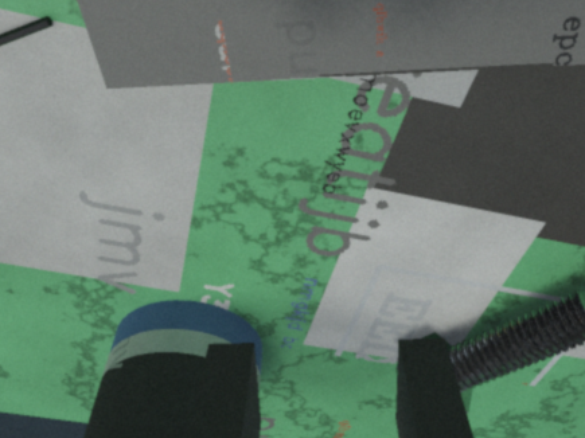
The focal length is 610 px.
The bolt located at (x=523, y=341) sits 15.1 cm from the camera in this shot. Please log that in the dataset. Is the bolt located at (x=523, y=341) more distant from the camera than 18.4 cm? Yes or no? No
